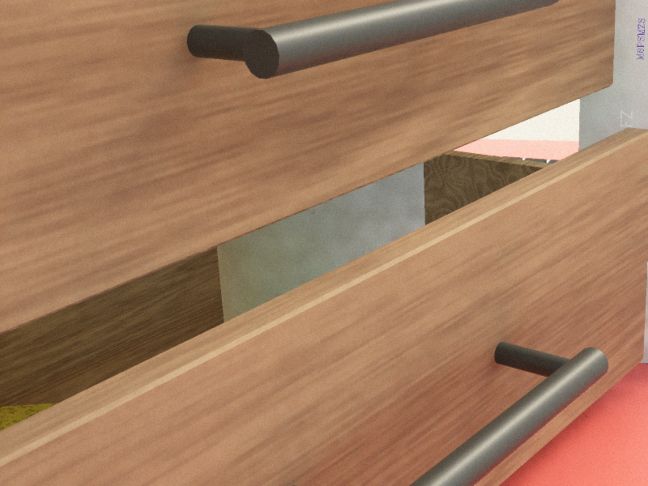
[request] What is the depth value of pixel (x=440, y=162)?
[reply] 0.497 m
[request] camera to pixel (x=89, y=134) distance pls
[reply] 0.235 m
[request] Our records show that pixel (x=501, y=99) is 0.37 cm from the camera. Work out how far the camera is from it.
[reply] It looks closer to 0.372 m, so I'd double-check that 0.37 cm.
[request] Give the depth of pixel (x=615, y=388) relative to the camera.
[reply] 0.477 m
